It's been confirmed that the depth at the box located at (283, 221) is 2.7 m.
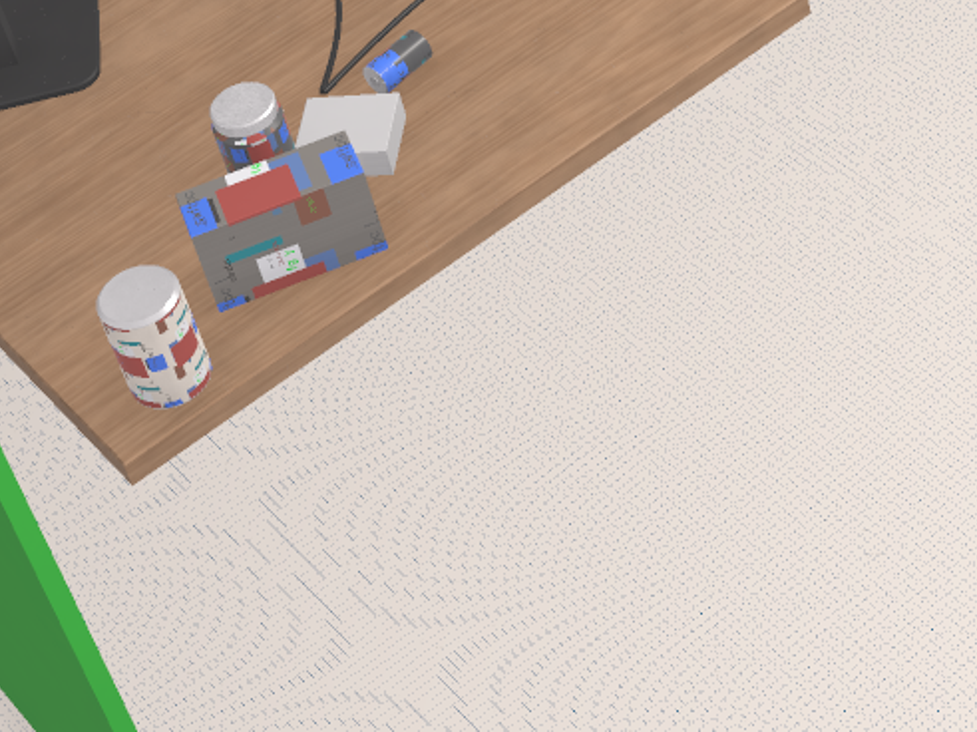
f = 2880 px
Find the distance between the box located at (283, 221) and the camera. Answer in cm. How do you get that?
Distance = 270.0 cm (your figure)
So the depth is 270.0 cm.
